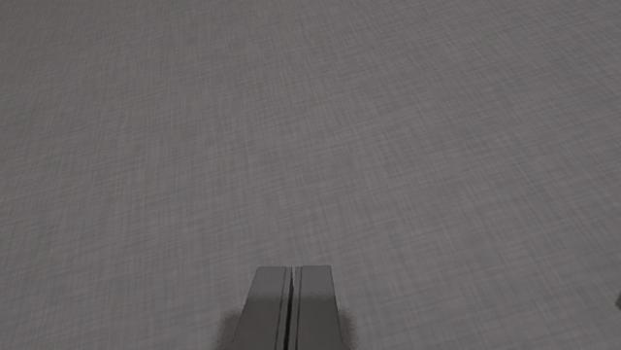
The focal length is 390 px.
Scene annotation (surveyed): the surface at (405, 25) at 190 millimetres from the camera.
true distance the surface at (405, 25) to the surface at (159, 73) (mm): 126
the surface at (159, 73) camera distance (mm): 202
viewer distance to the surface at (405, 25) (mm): 190
